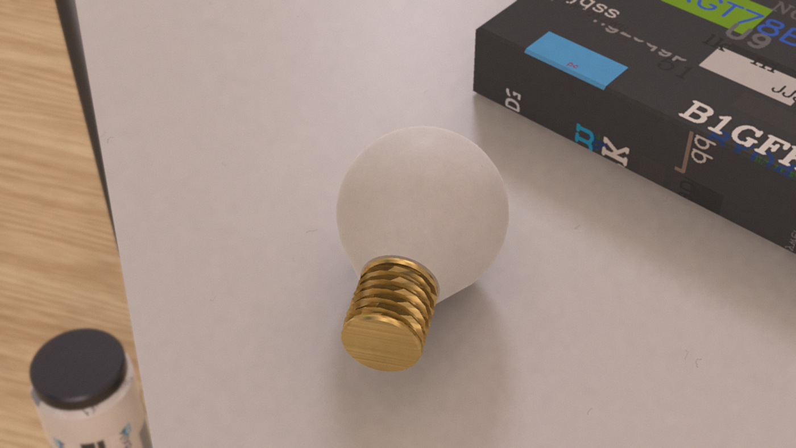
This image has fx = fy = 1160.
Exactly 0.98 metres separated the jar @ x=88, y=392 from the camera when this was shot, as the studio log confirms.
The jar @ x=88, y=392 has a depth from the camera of 0.98 metres.
